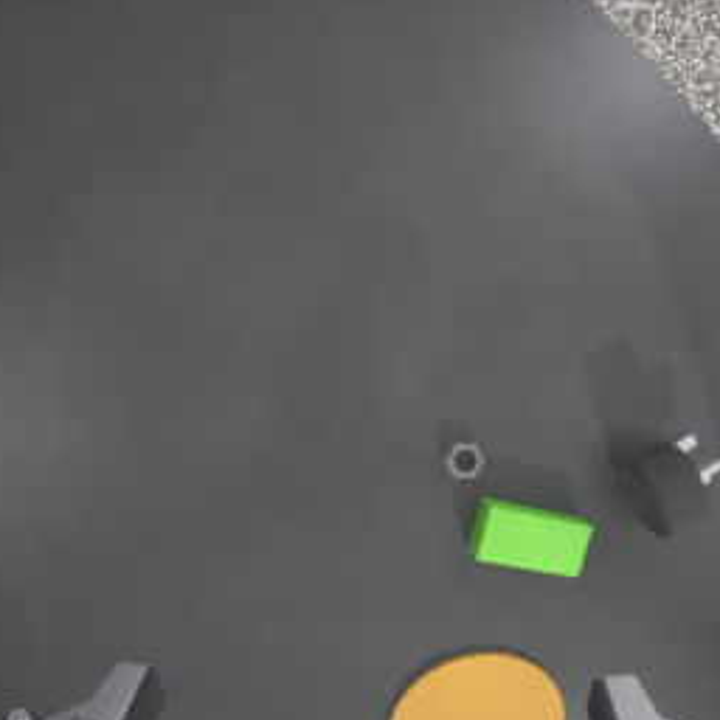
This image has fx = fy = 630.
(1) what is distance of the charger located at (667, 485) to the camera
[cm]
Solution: 25.8 cm.
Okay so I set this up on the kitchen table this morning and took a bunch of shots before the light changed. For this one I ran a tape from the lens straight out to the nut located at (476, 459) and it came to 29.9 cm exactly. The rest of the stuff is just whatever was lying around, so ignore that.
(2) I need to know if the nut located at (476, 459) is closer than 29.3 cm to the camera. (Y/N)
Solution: N.
